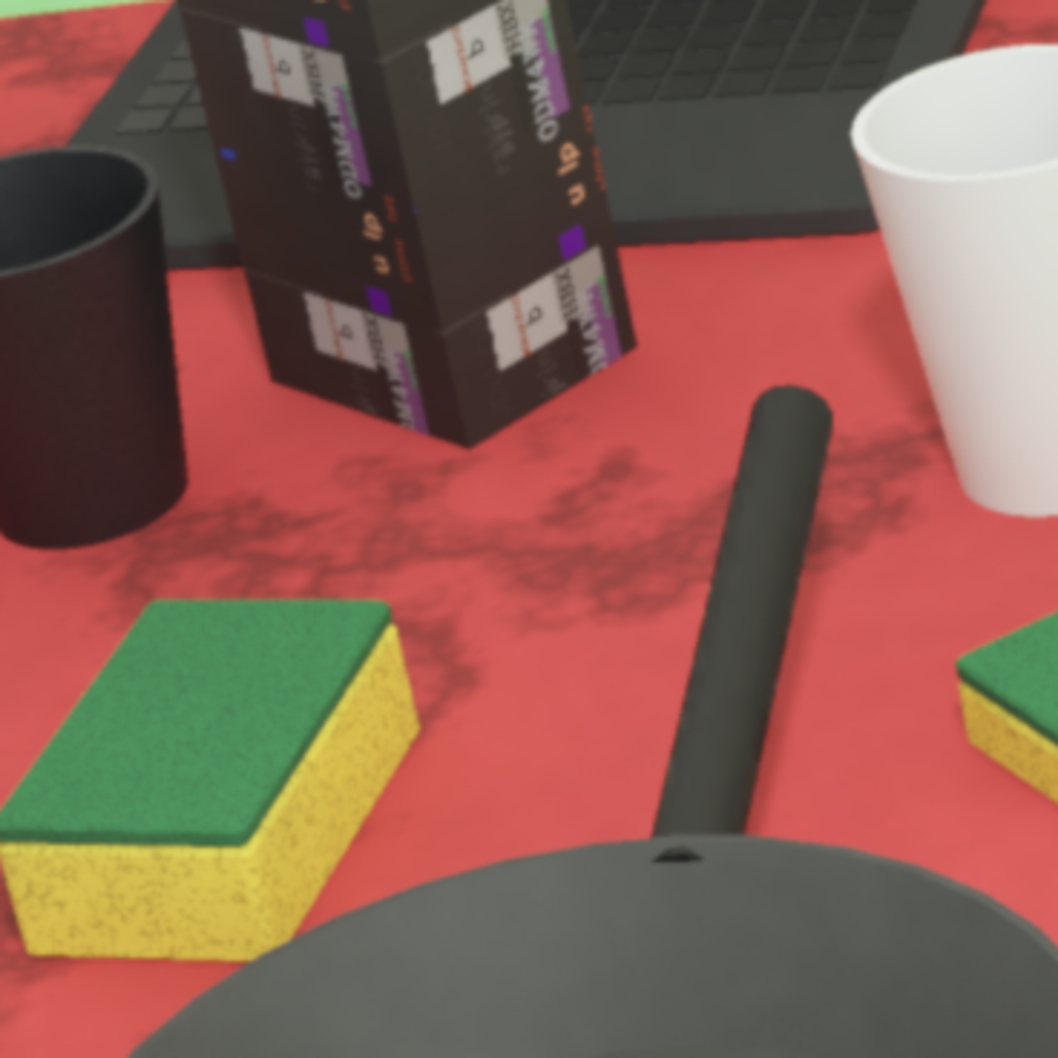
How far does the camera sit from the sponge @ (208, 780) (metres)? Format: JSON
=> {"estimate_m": 1.28}
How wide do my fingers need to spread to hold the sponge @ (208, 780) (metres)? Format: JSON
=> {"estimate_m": 0.1}
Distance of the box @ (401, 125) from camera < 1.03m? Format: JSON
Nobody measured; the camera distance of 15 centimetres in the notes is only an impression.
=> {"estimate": false}
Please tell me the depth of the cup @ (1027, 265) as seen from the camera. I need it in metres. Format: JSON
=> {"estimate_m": 1.35}
